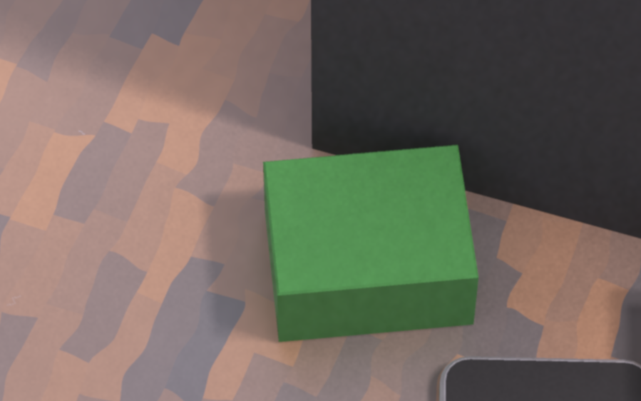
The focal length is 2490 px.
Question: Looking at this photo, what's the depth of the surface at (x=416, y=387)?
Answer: 88 cm

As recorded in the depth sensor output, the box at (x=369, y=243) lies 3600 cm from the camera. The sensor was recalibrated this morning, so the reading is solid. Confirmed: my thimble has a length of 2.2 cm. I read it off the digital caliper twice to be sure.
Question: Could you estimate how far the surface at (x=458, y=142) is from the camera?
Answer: 89.8 cm

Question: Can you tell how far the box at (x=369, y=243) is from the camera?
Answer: That 3600 cm doesn't fit this picture. I'd estimate 87 cm.

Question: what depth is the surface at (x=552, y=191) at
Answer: 90.5 cm

